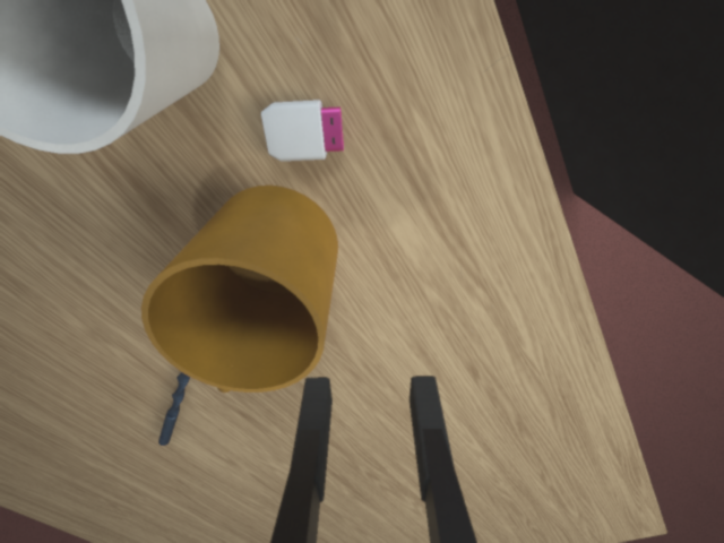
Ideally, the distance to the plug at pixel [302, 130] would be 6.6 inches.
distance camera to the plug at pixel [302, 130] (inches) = 7.2
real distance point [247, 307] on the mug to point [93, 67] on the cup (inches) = 5.8
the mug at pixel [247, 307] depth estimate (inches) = 9.1
